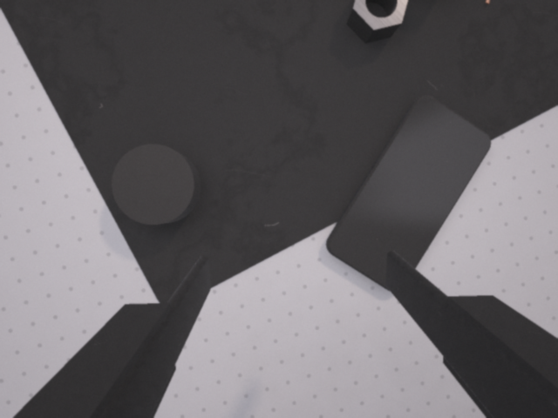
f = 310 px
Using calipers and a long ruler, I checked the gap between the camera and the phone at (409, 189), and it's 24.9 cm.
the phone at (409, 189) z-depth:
24.9 cm.
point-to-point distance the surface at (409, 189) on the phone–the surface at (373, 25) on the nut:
12.8 cm.
